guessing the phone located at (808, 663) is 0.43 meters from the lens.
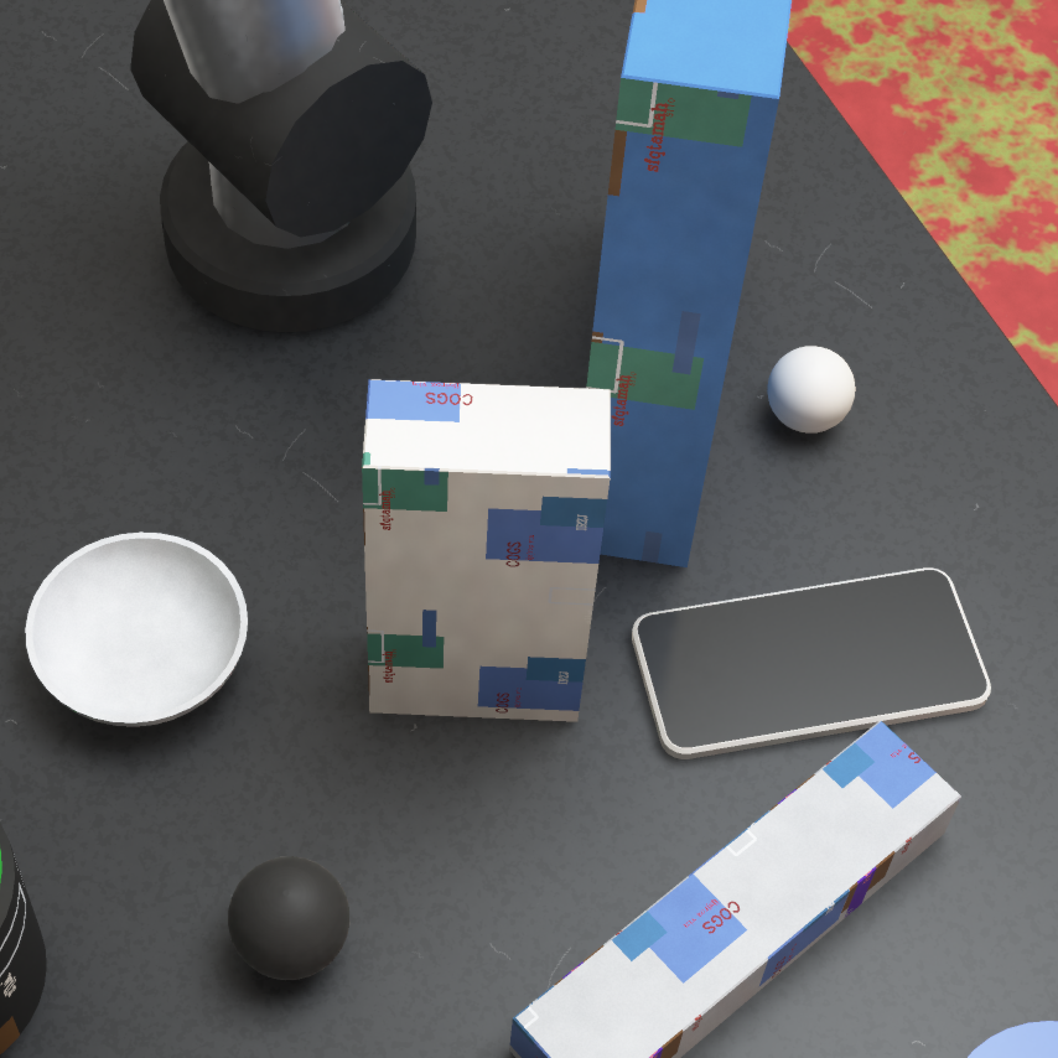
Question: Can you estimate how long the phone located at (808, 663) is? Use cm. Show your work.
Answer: Distance from the camera ≈ 95.5 cm
Edge pixels: (645, 690), (970, 634)
Size in the image = √((970 − 645)² + (690 − 634)²) = 330 px
Focal length ≈ 2220 px
Physical size = distance from the camera × size in the image / focal length = 95.5 × 330 / 2220 = 14.2 cm
